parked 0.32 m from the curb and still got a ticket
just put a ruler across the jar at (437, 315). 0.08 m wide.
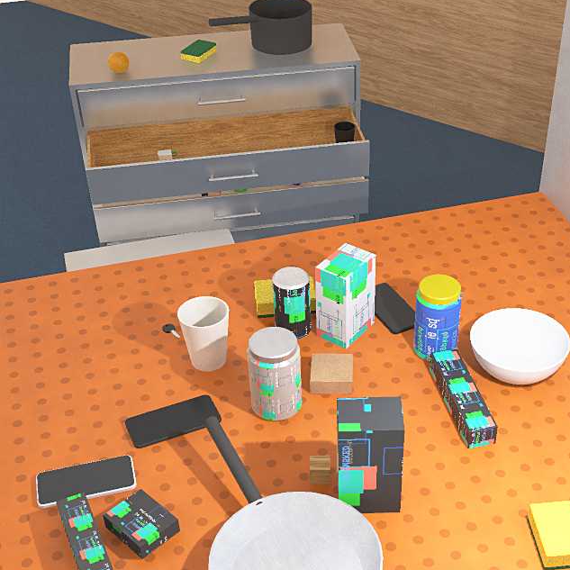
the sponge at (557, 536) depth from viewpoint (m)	1.44
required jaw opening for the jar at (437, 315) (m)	0.08
